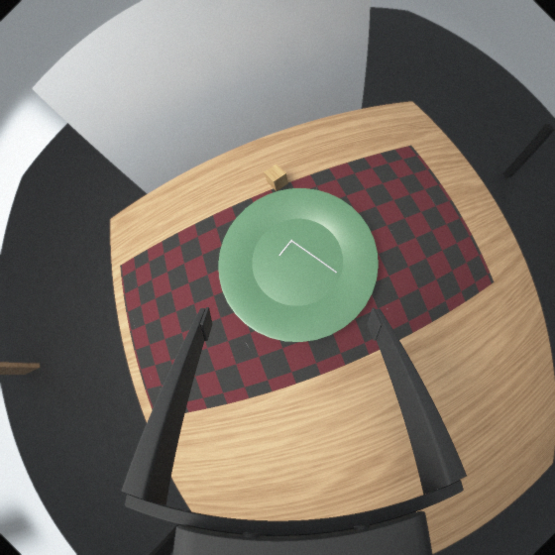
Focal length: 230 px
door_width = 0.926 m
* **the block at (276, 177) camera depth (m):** 0.363
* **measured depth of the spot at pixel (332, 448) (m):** 0.281
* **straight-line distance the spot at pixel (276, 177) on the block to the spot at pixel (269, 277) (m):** 0.165
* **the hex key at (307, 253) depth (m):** 0.35
